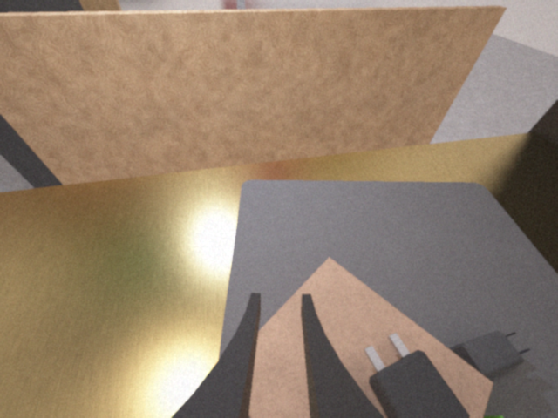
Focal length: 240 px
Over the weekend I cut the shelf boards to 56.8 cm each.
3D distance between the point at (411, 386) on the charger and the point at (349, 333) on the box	5.1 cm
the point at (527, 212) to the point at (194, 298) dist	43.2 cm
